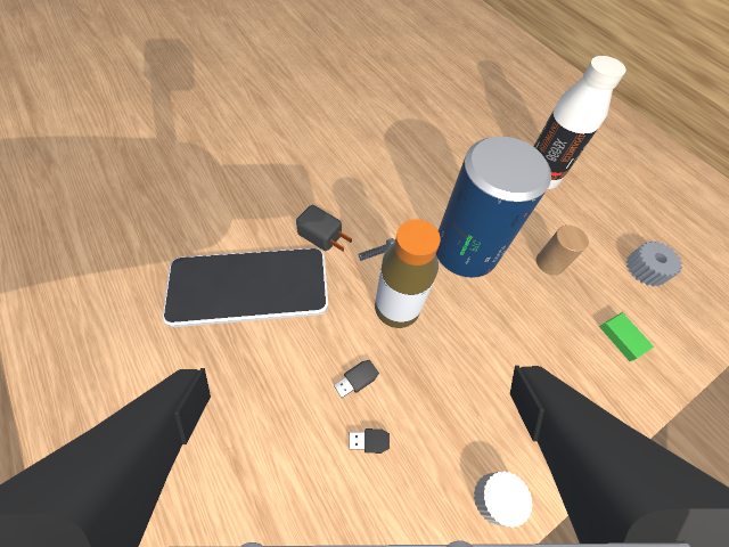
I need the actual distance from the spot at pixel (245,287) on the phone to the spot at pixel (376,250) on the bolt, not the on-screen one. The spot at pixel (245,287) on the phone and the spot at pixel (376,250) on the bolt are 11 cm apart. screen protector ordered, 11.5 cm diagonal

11 cm

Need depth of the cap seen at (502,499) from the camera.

23.5 cm

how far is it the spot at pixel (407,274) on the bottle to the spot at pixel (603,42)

41.9 cm

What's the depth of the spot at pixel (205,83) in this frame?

44 cm

